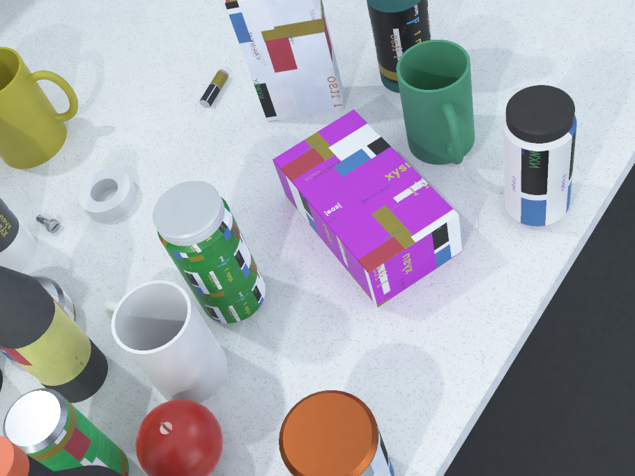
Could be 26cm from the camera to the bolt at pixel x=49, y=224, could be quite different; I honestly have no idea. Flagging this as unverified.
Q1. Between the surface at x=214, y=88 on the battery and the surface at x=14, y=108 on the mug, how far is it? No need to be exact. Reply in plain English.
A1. Close to 22cm.

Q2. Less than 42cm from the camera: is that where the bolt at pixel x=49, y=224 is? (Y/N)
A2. N

